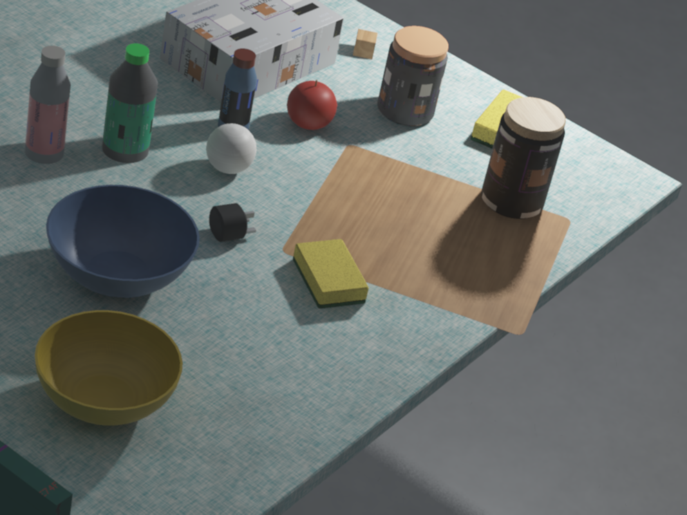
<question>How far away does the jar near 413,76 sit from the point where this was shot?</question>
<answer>Roughly 270 centimeters</answer>
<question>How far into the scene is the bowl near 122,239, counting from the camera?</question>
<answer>Roughly 244 centimeters</answer>
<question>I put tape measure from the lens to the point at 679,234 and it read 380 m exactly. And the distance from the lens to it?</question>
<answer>That 380 m doesn't fit this picture. I'd estimate 378 centimeters.</answer>
